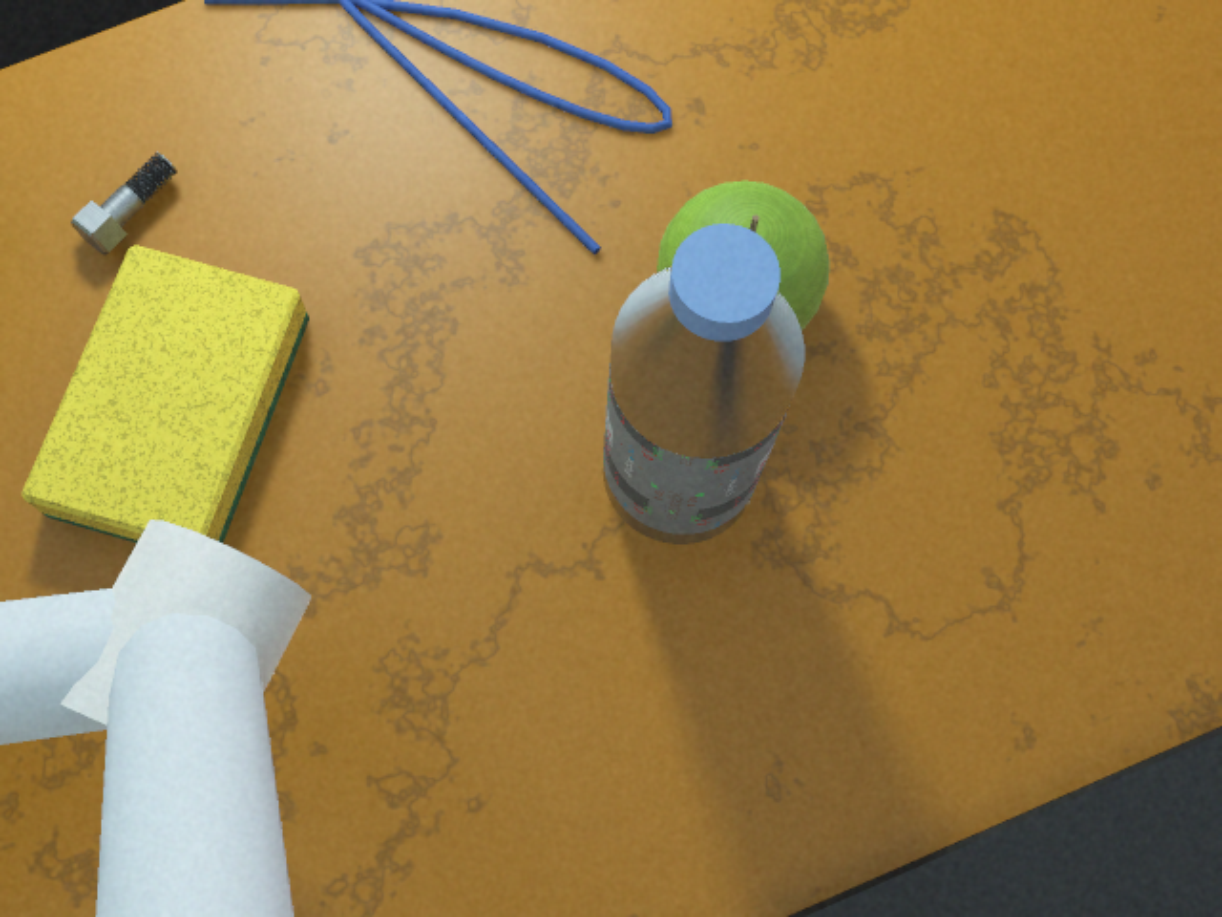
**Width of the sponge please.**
Around 0.074 m.

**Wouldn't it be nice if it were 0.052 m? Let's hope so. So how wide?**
Around 0.074 m.

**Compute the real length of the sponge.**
Around 0.111 m.

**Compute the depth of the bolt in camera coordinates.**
Around 0.571 m.

